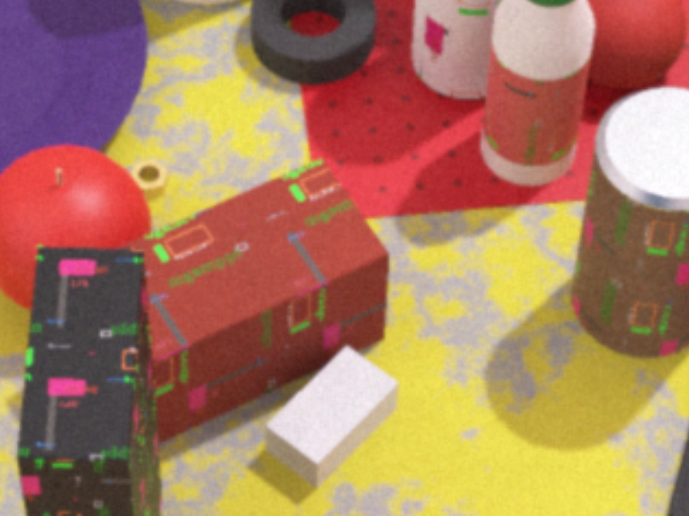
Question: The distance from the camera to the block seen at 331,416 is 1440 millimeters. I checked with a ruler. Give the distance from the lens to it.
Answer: 1440 millimeters.

